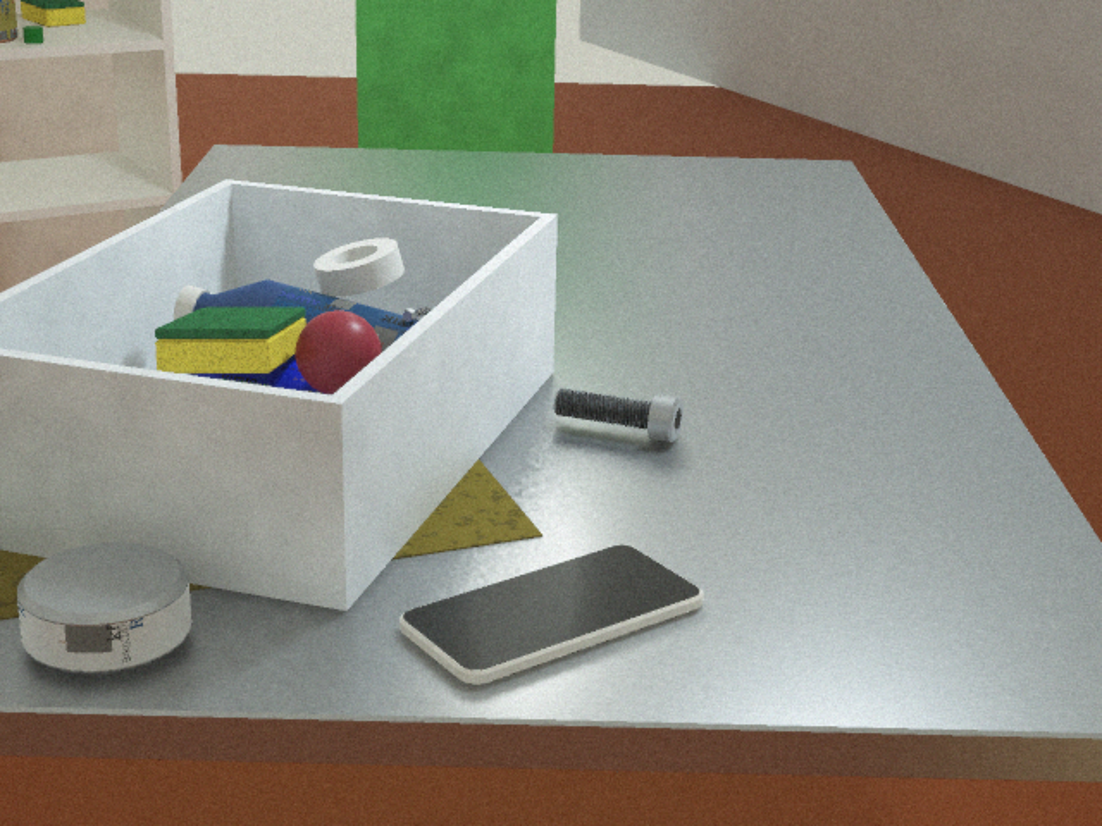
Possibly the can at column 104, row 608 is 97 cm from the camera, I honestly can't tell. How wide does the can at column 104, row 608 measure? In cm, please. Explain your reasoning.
Distance from the camera ≈ 83.9 cm
Opposite edges: (18, 608), (190, 608)
Size in pixels = 190 − 18 = 172 px
Focal length ≈ 1670 px
True size = distance from the camera × size in pixels / focal length = 83.9 × 172 / 1670 = 8.6 cm
